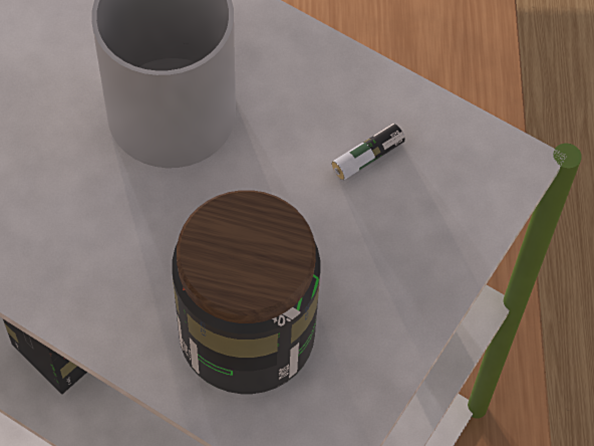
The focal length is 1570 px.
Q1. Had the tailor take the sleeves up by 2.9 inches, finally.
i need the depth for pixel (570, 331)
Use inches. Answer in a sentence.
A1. Relative to the camera, pixel (570, 331) sits at a depth of 85.2 inches.

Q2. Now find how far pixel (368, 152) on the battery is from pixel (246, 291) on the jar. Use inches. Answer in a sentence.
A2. Measured point to point, pixel (246, 291) on the jar and pixel (368, 152) on the battery are 7.7 inches apart.

